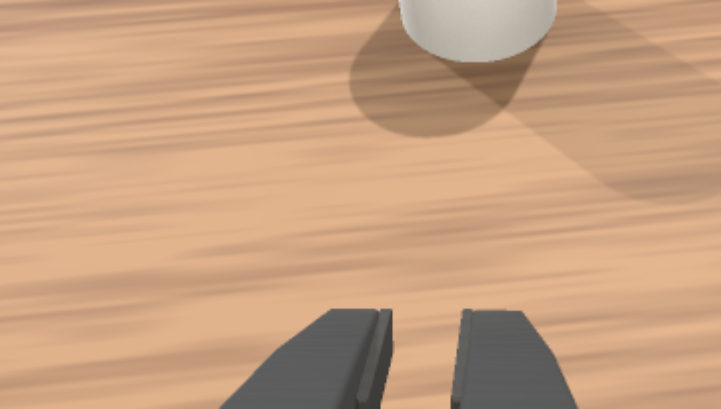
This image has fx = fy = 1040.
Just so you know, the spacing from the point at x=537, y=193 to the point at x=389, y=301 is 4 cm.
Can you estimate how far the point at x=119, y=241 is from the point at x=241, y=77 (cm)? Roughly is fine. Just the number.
5
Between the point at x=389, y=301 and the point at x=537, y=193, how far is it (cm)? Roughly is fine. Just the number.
4
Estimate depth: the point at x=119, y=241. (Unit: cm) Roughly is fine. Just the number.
23
